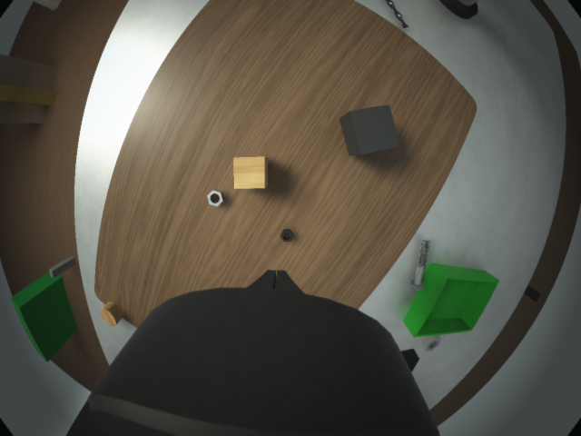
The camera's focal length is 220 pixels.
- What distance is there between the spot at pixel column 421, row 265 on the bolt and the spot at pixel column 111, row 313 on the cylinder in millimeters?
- 480 millimeters
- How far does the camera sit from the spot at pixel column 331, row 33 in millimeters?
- 186 millimeters
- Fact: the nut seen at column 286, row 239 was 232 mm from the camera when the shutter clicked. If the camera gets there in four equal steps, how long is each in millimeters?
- 58 millimeters
